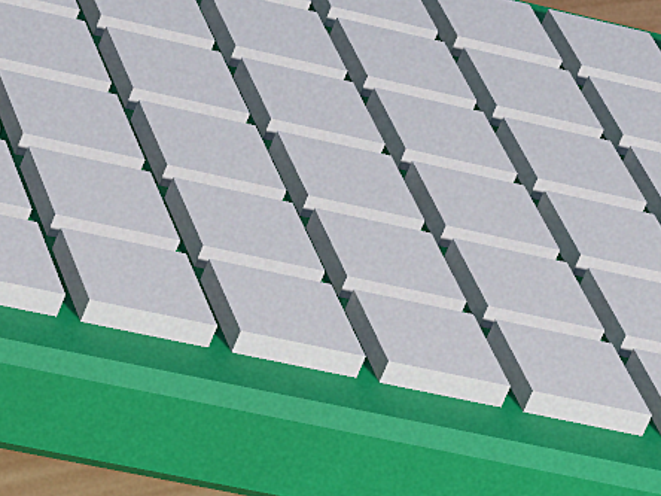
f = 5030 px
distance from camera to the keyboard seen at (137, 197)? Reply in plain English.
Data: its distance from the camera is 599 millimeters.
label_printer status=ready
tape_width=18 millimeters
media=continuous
You said it's 599 millimeters.
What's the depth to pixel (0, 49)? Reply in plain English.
The camera is 621 millimeters from pixel (0, 49).
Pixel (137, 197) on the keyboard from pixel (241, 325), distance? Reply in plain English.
I get 27 millimeters.
